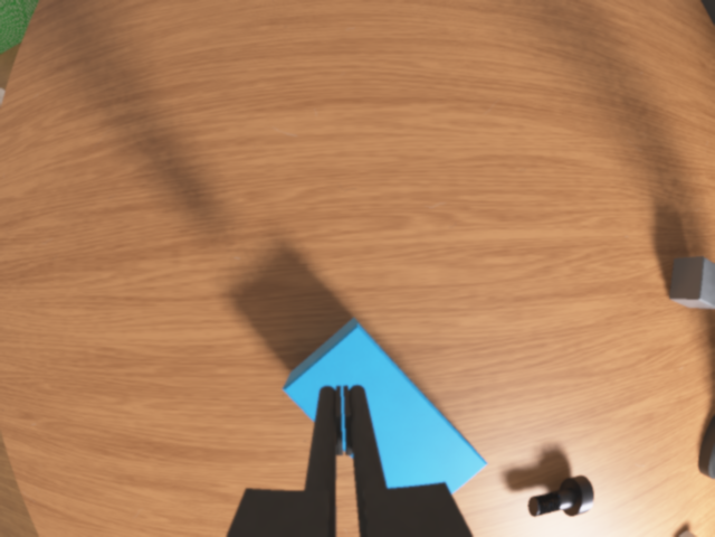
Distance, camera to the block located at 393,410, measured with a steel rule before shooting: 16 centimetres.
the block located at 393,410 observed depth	16 centimetres
